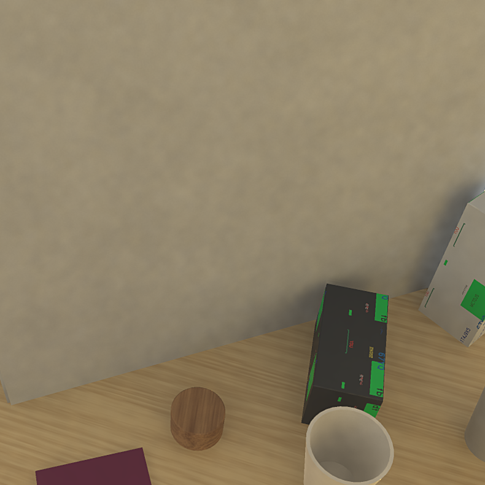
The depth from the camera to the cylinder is 632 millimetres.
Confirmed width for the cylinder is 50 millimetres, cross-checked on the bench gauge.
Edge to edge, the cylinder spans 50 millimetres.
